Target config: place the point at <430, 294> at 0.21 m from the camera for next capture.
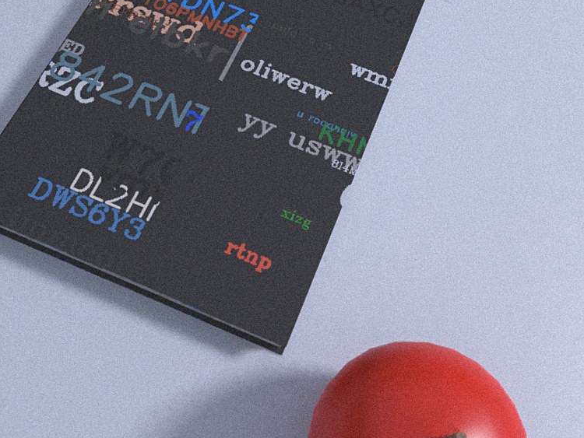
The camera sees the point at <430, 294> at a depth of 0.242 m.
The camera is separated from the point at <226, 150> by 0.24 m.
